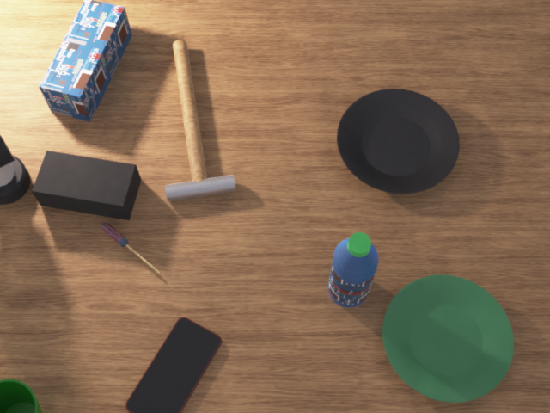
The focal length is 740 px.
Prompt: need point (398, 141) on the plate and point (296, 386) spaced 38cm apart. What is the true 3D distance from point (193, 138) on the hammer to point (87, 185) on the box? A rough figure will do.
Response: roughly 19cm

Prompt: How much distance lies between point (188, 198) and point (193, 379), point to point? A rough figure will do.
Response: roughly 29cm

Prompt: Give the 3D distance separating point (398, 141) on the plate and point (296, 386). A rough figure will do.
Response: roughly 44cm

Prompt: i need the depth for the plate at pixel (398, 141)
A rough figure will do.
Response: roughly 123cm

